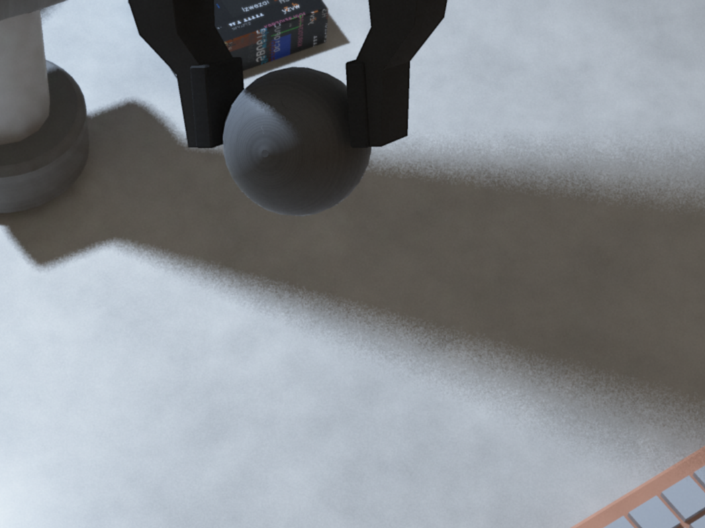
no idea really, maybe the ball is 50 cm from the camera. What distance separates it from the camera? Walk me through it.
True size ≈ 3.7 cm
Opposite edges: (228, 169), (348, 120)
Apparent size = √((348 − 228)² + (169 − 120)²) = 130 px
Focal length ≈ 1770 px
Depth = focal length × true size / apparent size = 1770 × 3.7 / 130 = 50.4 cm
